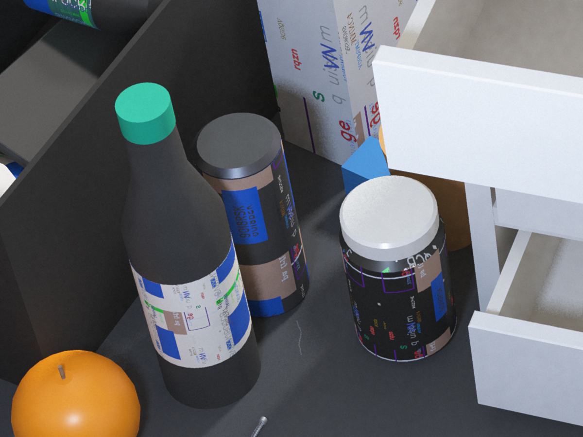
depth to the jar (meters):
1.35
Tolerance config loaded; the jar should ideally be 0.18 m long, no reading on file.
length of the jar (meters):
0.12
